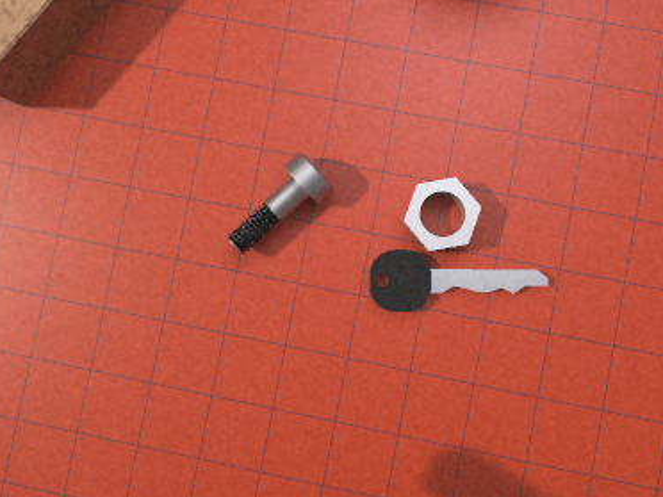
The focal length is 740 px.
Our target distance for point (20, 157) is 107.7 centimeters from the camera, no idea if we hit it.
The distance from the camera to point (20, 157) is 22.8 centimeters.
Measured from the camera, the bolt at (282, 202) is 21 centimeters away.
